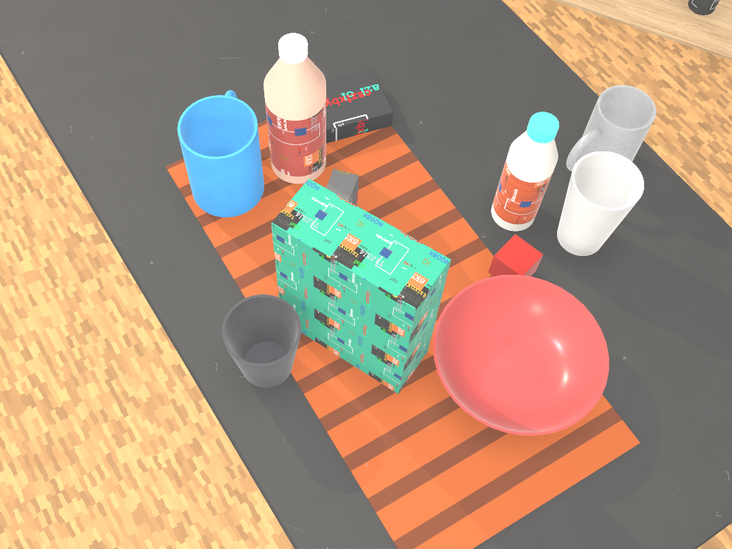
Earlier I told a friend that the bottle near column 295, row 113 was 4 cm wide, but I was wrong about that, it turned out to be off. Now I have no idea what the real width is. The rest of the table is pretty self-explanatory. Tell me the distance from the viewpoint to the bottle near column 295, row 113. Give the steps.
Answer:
Physical size ≈ 6.5 cm
Edge pixels: (265, 108), (325, 108)
Size in pixels = 325 − 265 = 60 px
Focal length ≈ 860 px
Distance from the camera = focal length × physical size ÷ size in pixels = 860 × 6.5 ÷ 60 = 93.2 cm
